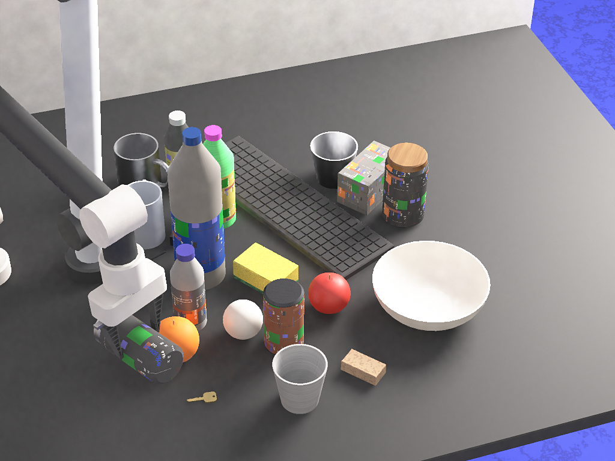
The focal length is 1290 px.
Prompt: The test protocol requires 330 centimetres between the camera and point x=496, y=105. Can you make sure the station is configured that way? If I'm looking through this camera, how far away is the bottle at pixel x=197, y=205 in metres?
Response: Roughly 2.12 metres from the viewpoint.

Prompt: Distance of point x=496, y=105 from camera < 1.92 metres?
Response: no

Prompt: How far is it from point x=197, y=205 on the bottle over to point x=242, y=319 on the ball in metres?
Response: I get 0.2 metres.

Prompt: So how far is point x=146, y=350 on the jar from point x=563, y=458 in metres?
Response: Around 1.46 metres.

